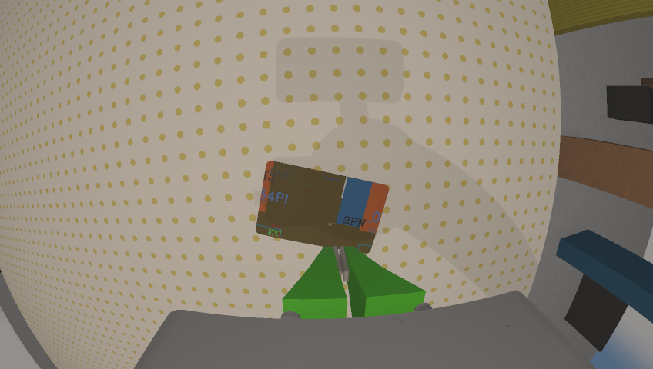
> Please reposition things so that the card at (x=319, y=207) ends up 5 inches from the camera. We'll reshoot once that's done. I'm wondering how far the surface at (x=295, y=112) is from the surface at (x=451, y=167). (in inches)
5 inches
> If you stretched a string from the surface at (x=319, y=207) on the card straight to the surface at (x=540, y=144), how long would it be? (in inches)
8 inches
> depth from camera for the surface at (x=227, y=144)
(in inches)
7 inches
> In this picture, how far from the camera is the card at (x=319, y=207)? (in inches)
7 inches
